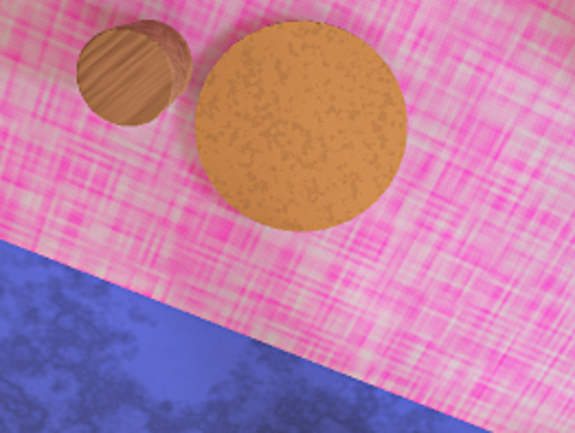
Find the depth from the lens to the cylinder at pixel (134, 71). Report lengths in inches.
about 9.9 inches
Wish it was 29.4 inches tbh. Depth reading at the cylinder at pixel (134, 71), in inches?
about 9.9 inches
